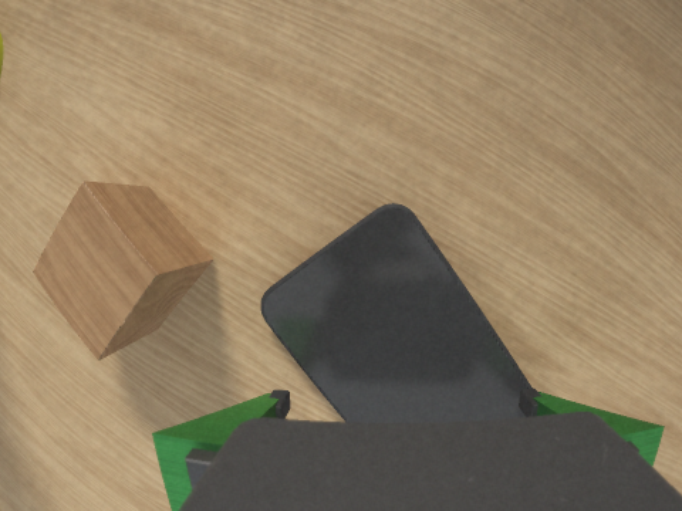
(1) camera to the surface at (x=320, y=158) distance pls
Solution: 15.1 cm
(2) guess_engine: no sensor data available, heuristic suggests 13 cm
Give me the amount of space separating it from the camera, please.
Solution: 15.1 cm
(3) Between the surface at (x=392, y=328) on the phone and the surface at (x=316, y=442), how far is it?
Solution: 8.1 cm
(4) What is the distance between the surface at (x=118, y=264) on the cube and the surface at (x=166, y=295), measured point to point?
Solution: 2.7 cm
